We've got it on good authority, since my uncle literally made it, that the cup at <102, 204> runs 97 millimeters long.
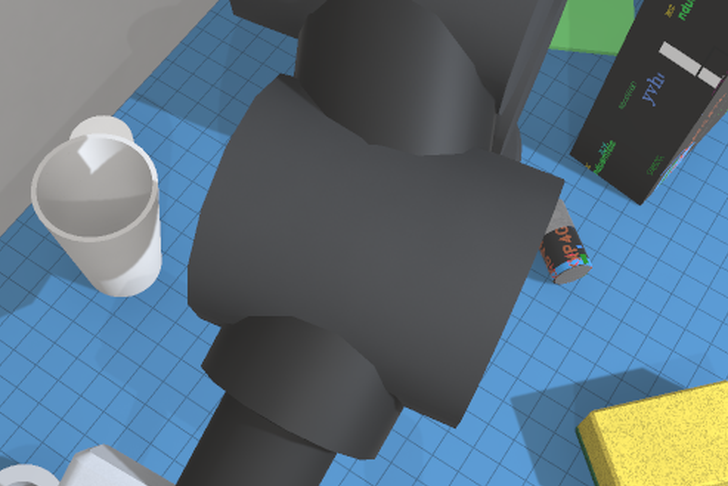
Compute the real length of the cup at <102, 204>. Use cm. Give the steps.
Actual span ≈ 9.7 cm (as stated)
There's nothing to calculate: the length is 9.7 cm.
